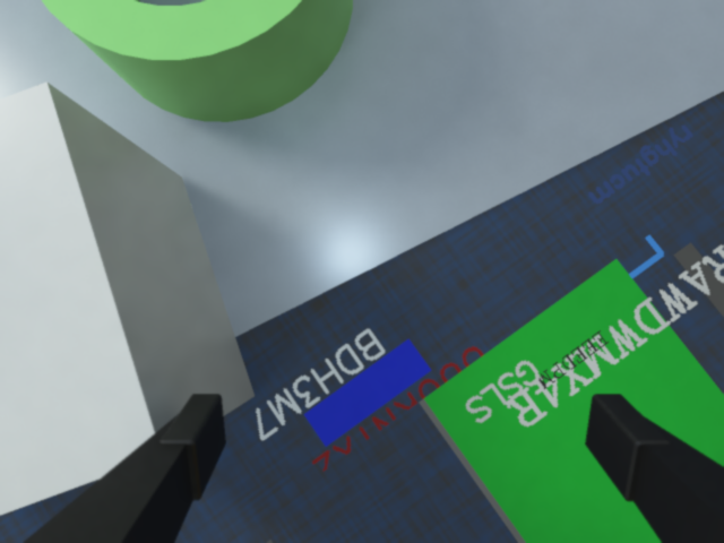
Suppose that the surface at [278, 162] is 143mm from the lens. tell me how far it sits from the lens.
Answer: 143mm
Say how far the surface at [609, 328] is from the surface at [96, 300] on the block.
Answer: 131mm
